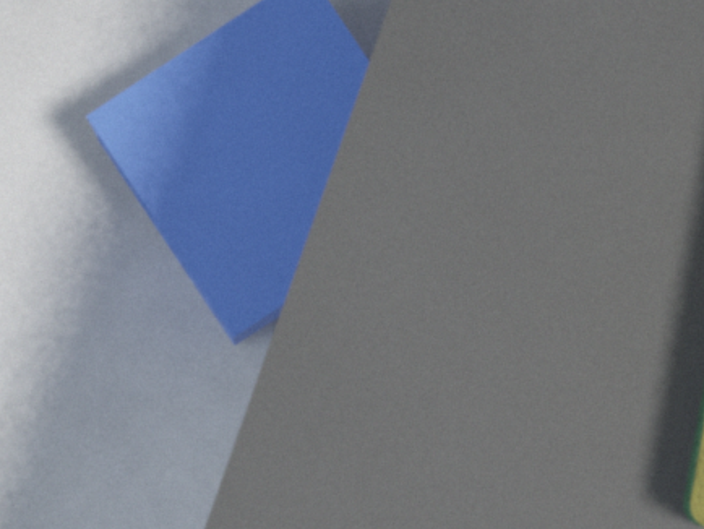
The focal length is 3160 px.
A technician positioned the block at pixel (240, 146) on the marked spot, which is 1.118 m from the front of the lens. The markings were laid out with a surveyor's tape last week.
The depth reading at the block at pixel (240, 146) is 1.118 m.
